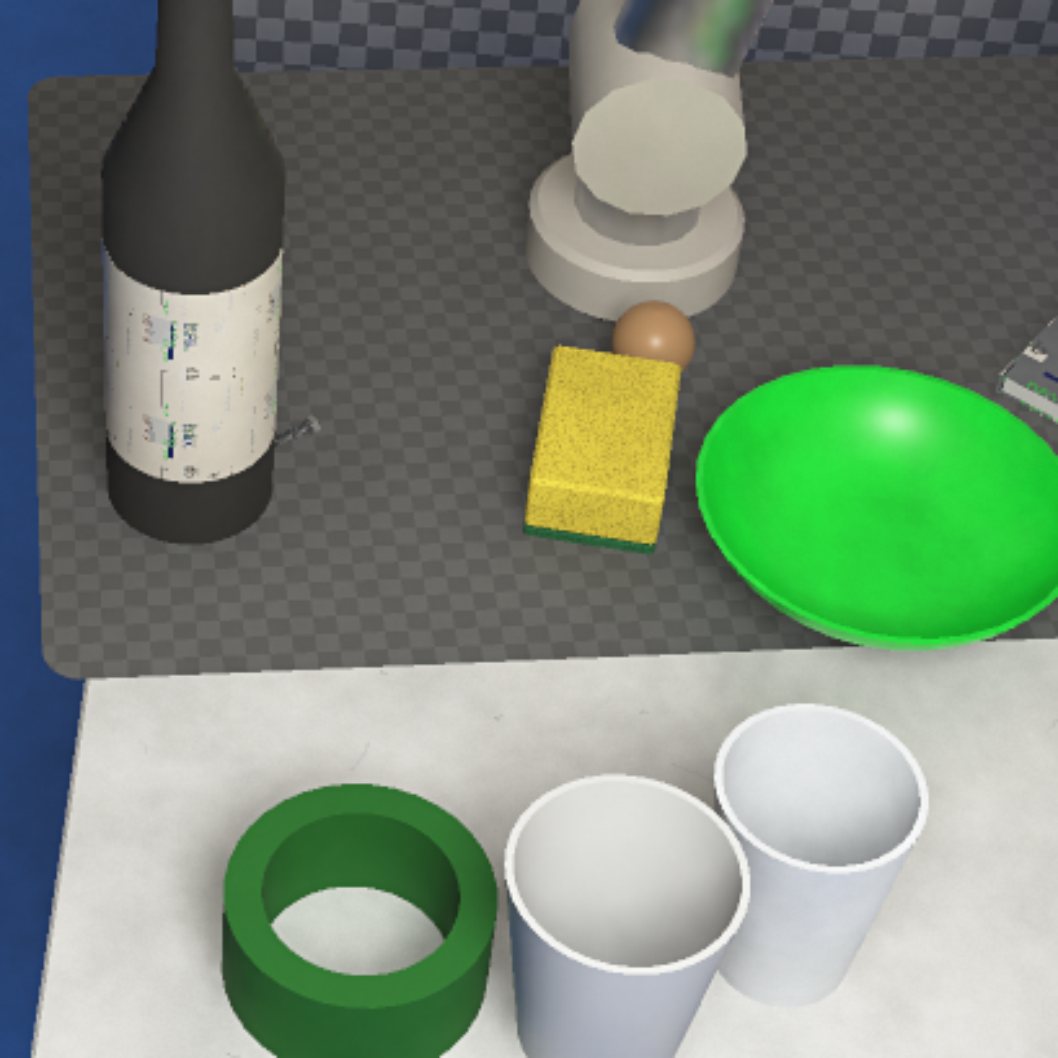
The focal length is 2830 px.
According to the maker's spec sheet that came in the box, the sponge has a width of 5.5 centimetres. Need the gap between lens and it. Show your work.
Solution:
Physical size ≈ 5.5 cm (as stated)
Endpoints: (538, 439), (668, 459)
Apparent size = √((668 - 538)² + (459 - 439)²) = 132 px
Distance = focal length · physical size / apparent size = 2830 · 5.5 / 132 = 117.9 cm
